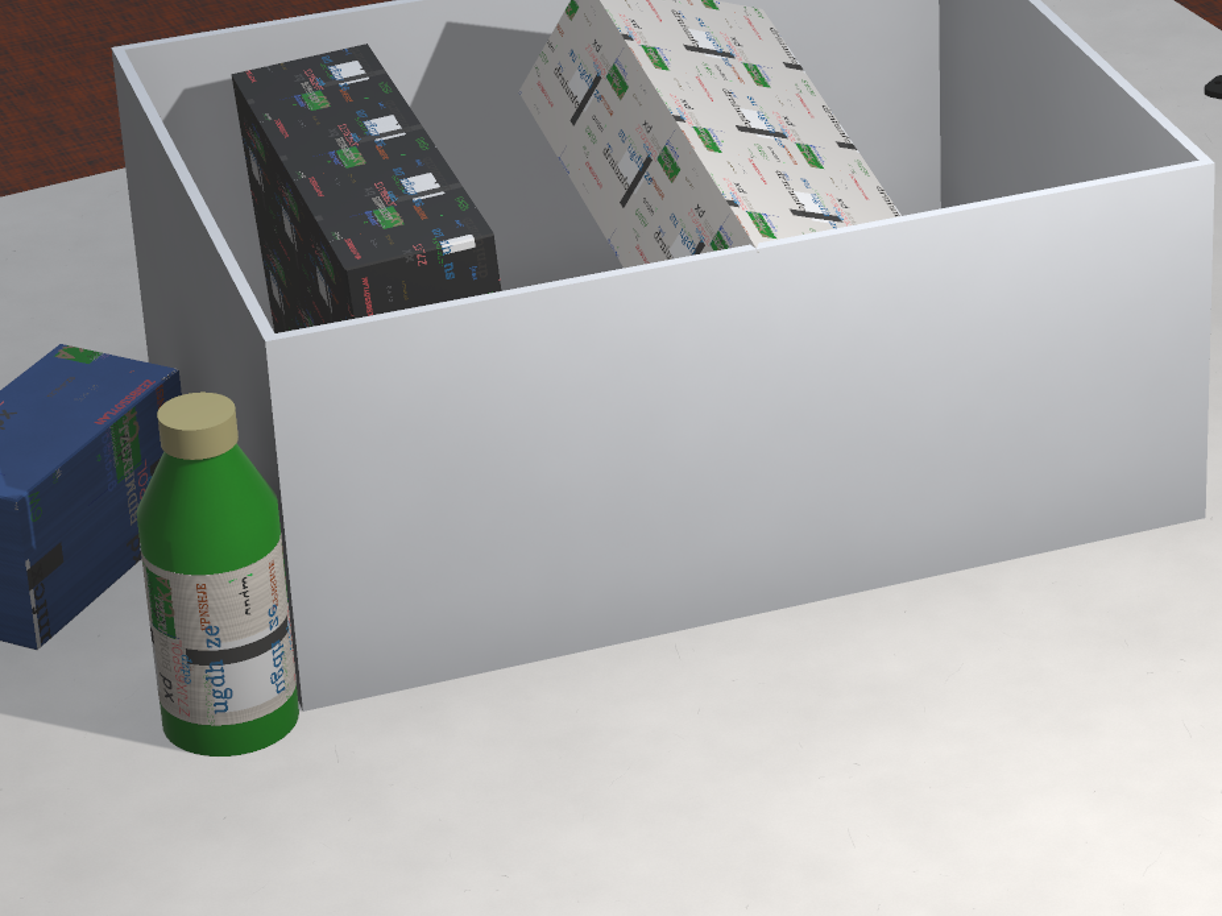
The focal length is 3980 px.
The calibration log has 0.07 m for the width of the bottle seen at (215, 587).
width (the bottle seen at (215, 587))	0.07 m
